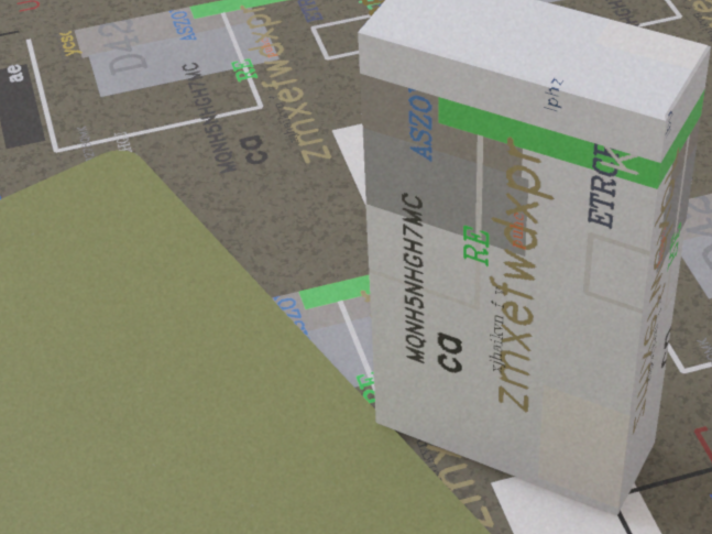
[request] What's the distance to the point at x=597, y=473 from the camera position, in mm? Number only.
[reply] 540
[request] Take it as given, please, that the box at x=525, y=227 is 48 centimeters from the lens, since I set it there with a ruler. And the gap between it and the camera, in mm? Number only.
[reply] 480
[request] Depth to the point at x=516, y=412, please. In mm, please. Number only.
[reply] 540
